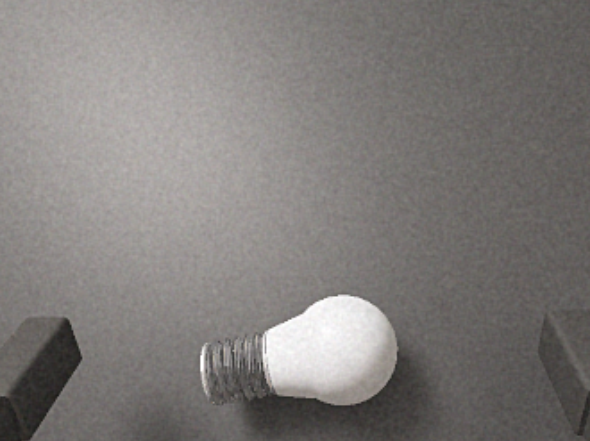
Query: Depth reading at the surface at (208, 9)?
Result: 17 centimetres
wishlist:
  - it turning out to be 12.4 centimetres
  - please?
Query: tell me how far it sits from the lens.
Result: 17 centimetres
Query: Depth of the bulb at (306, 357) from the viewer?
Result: 10.6 centimetres
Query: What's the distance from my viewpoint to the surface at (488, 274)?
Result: 12.5 centimetres
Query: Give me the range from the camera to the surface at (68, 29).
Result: 17.8 centimetres
